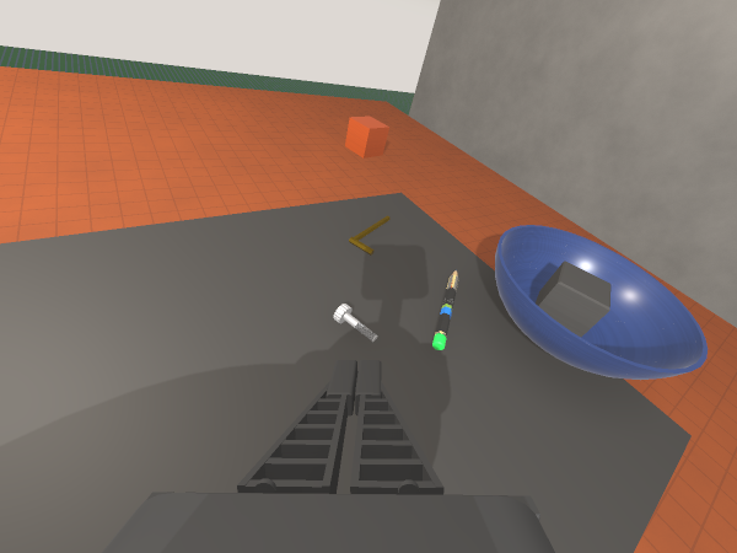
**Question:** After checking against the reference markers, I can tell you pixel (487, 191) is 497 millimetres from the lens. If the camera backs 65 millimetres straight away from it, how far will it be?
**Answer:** That comes to 562 millimetres.

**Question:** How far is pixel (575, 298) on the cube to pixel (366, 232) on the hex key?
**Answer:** Straight line: 195 millimetres.

